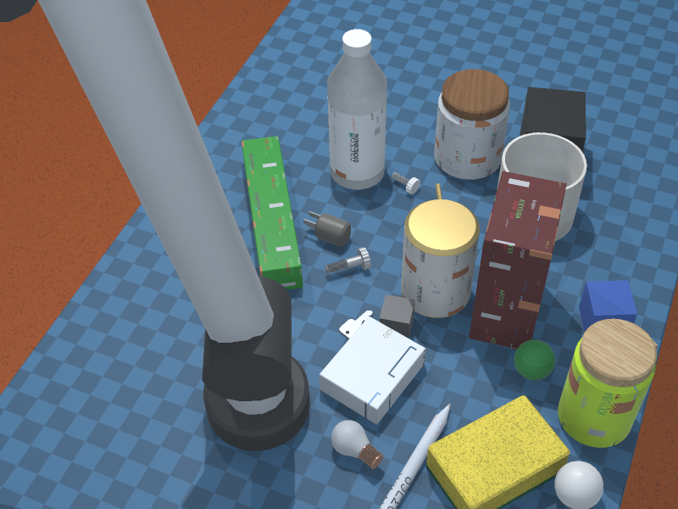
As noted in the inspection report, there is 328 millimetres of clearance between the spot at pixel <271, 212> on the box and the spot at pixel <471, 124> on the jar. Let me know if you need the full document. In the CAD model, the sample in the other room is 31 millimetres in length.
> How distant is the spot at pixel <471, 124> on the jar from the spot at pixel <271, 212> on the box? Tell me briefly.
328 millimetres
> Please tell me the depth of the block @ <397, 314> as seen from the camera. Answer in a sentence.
The depth is 1342 millimetres.
